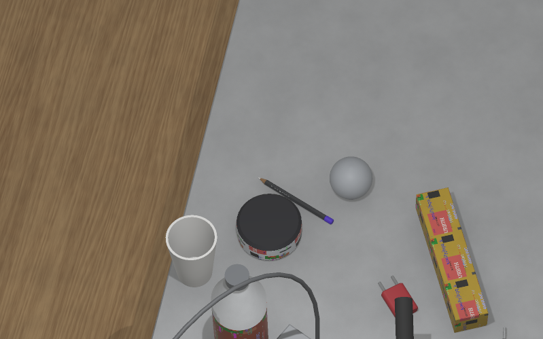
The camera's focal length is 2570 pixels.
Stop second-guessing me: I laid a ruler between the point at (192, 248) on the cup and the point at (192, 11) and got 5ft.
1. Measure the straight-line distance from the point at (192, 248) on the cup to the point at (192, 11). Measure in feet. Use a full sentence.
The Euclidean distance from the point at (192, 248) on the cup to the point at (192, 11) measures 5ft.
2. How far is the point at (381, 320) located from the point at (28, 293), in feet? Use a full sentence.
From the point at (381, 320) to the point at (28, 293) it is 4ft.
